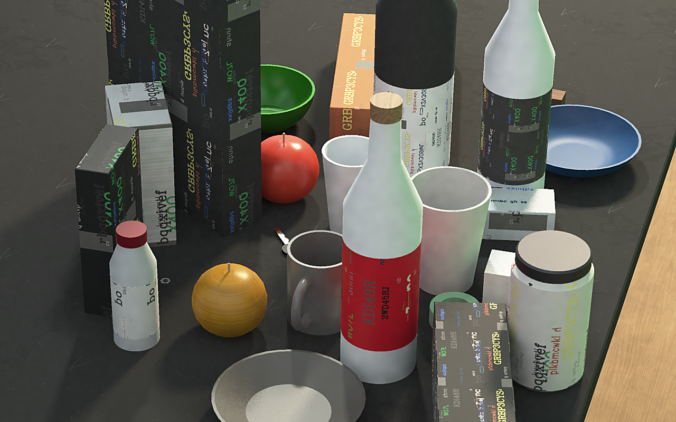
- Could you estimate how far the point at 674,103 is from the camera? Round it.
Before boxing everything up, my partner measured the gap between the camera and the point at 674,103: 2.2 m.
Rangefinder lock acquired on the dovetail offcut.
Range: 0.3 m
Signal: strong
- 2.2 m
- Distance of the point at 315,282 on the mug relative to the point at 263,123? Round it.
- 0.3 m
